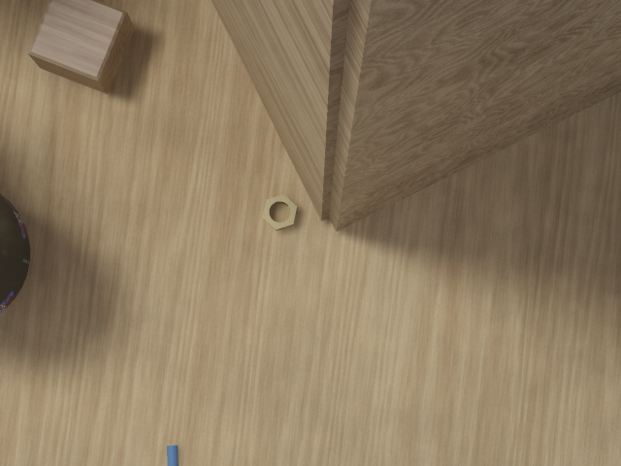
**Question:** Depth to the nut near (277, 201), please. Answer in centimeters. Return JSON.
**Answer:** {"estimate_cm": 63.3}

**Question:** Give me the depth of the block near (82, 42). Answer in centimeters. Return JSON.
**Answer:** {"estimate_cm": 61.6}

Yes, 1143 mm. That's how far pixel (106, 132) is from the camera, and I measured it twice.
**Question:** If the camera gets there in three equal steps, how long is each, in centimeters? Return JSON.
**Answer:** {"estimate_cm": 38.1}

